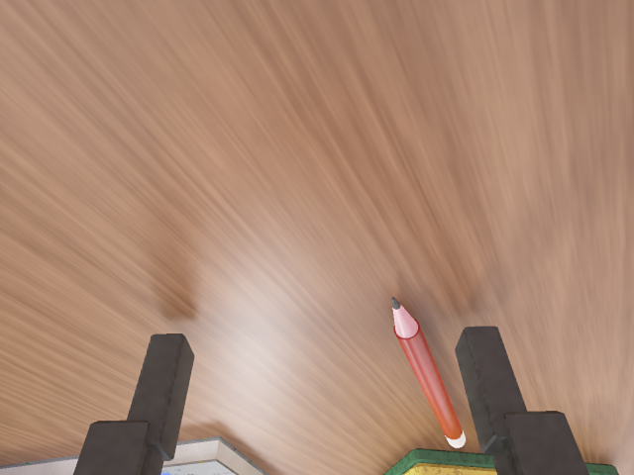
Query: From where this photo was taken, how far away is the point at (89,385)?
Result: 148 mm
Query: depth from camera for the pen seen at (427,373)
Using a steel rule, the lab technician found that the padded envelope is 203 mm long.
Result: 129 mm
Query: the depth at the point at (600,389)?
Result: 155 mm
